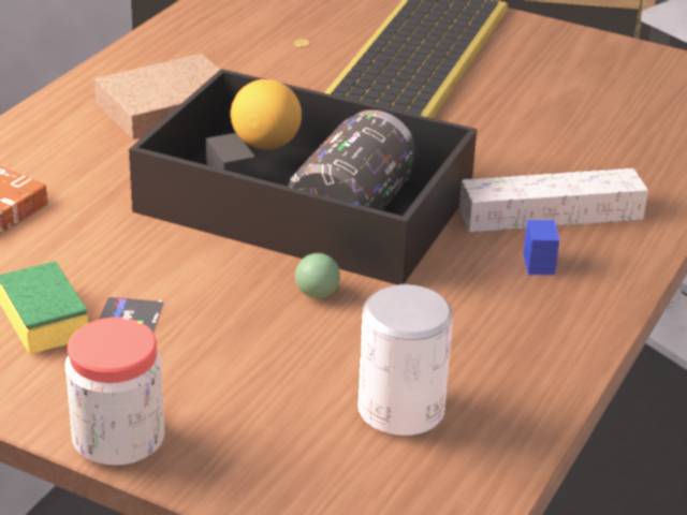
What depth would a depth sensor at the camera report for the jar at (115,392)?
The camera is 116.4 cm from the jar at (115,392).
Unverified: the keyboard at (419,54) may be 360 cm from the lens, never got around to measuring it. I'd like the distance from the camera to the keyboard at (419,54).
Roughly 182 cm.
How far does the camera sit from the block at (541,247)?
144.3 cm or so.
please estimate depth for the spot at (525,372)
It's about 133.3 cm away.
